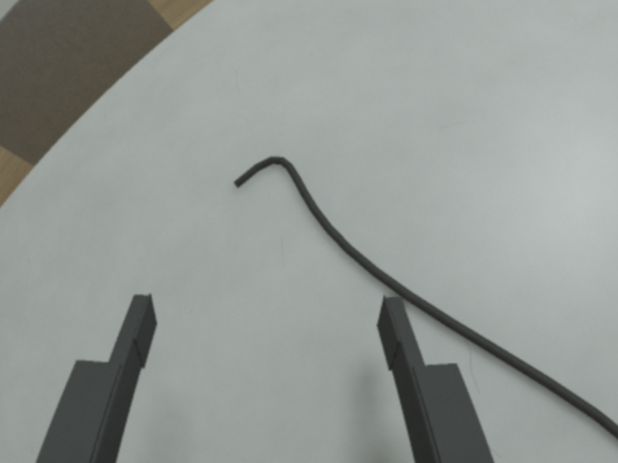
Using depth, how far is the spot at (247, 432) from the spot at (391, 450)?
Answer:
My estimate is 80 mm.
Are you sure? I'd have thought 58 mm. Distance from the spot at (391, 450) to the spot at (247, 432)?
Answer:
Roughly 80 mm in a straight line.
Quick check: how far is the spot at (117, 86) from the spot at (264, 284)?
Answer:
Estimated: 295 mm.
